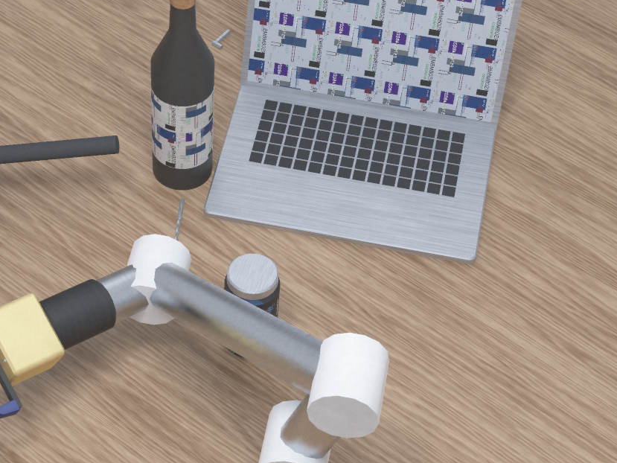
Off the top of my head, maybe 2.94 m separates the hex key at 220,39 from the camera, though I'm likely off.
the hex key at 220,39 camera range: 2.28 m.
